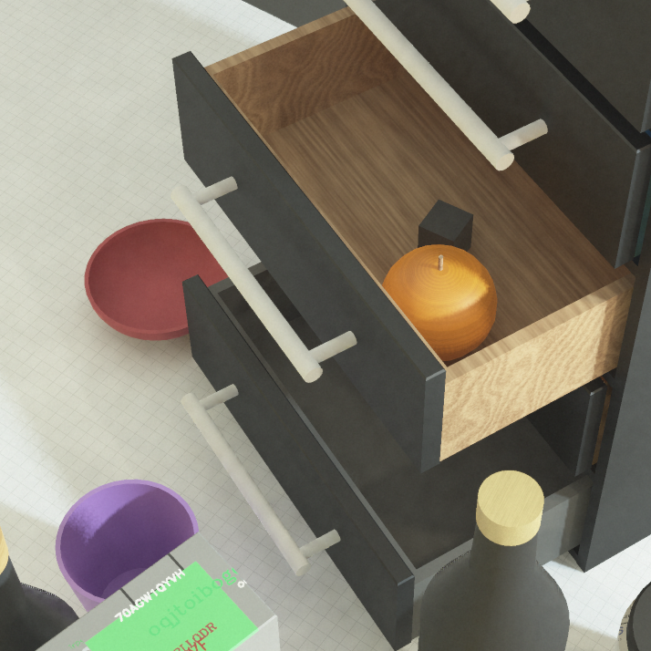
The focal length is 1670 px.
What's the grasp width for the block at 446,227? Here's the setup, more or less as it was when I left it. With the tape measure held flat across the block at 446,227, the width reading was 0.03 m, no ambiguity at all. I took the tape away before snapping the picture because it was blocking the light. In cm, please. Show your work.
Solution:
Actual size = 3.0 cm (from the question)
There's nothing to calculate: the width is 3.0 cm.
